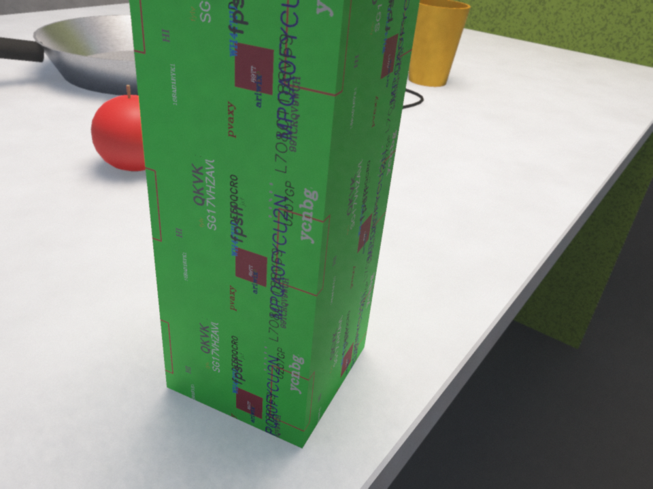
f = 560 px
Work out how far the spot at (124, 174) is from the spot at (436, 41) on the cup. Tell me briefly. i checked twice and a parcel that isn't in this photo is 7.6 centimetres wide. About 44.9 centimetres, straight-line.
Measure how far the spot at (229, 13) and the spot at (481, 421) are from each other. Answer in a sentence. I get 103.8 centimetres.
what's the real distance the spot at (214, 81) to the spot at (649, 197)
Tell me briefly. Around 218 centimetres, point to point.
